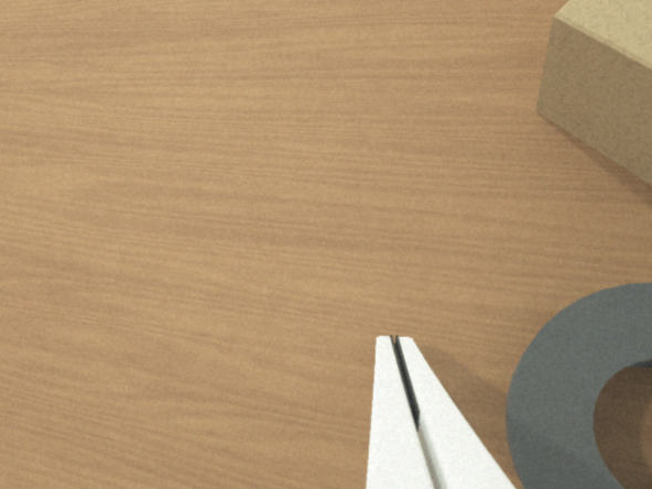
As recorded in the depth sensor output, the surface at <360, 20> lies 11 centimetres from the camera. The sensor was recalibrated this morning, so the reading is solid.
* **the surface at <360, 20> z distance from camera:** 11 centimetres
